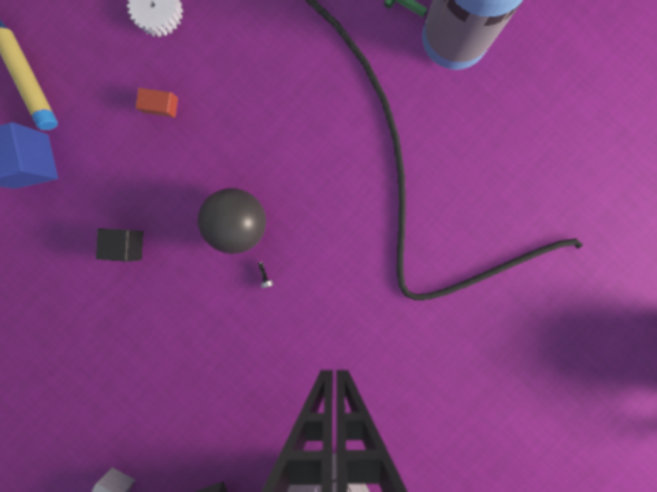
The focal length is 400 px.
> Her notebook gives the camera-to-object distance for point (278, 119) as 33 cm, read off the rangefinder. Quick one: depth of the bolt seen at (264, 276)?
32.5 cm
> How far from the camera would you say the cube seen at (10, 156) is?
30.3 cm
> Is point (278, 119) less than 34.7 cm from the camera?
yes
